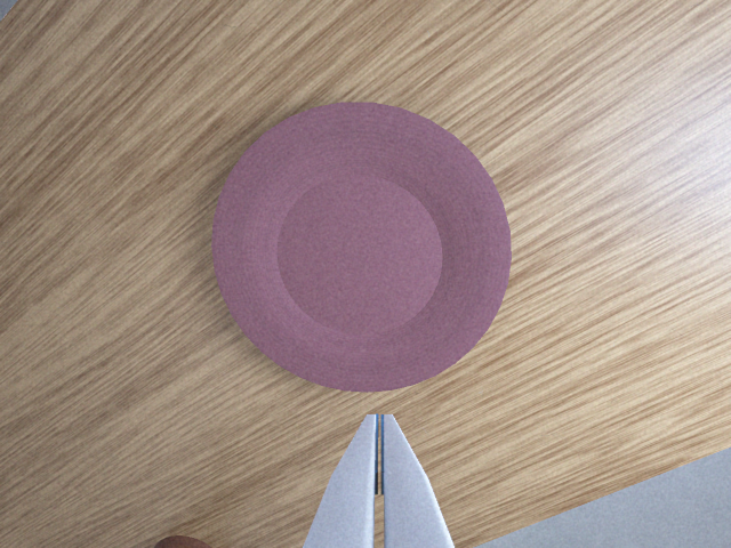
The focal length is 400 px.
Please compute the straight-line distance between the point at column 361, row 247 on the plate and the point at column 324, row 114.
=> 10.2 cm
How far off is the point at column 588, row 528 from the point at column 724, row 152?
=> 147.3 cm
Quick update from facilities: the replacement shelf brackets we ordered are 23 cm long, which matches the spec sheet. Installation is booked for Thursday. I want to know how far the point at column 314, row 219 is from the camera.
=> 31.7 cm
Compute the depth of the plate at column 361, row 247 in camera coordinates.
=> 32 cm
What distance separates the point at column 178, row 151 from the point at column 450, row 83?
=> 21.4 cm
